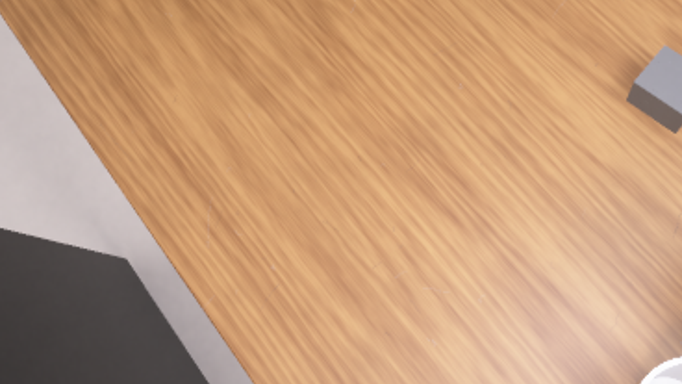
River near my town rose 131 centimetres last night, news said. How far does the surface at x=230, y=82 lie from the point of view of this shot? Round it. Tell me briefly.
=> That's 53 centimetres.
